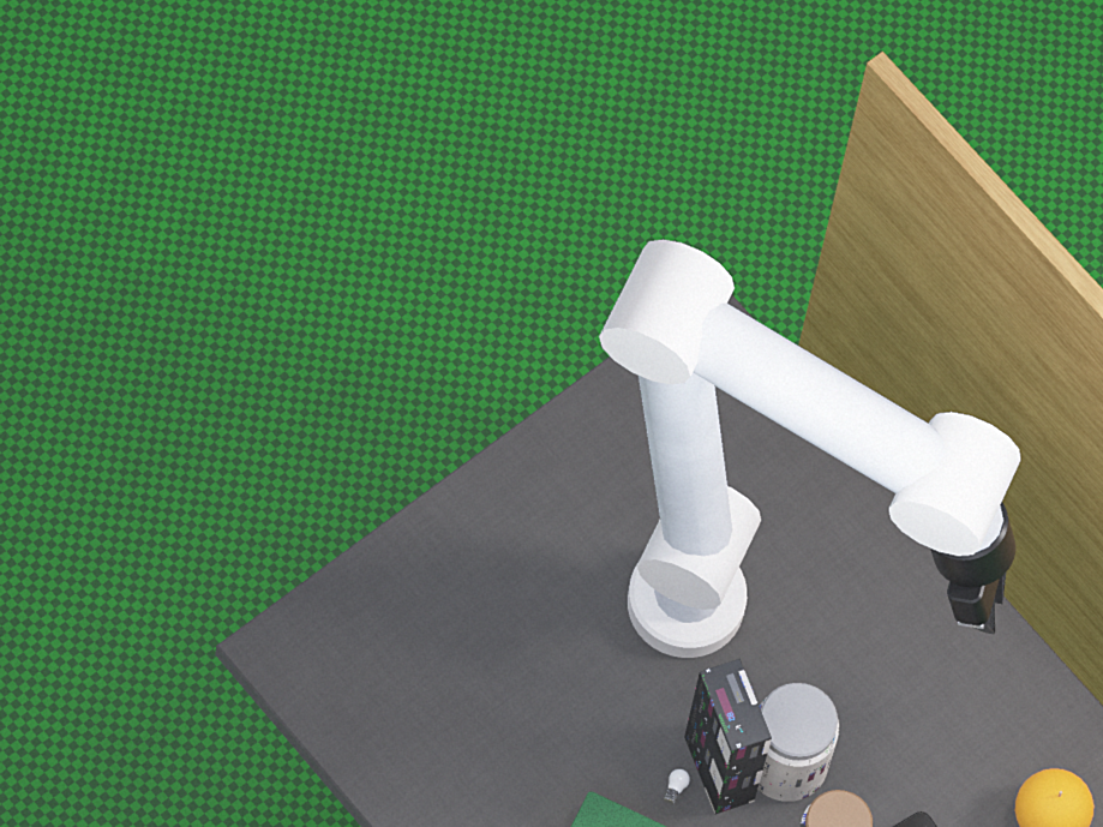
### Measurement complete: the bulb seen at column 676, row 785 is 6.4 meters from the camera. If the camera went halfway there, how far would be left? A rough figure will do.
It works out to 3.2 meters.

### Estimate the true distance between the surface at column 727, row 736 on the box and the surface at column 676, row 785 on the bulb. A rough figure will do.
Straight line: 0.2 meters.

